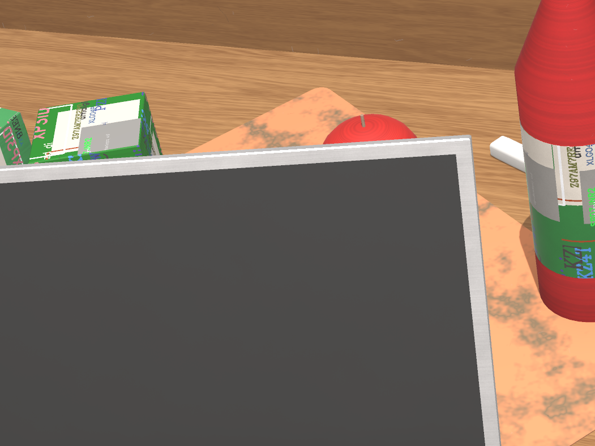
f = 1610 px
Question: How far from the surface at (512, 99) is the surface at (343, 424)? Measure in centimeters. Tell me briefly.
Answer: 42.9 cm

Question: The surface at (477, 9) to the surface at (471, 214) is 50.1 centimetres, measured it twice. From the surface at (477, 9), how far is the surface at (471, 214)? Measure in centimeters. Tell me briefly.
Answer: No need to estimate: it's 50.1 cm.

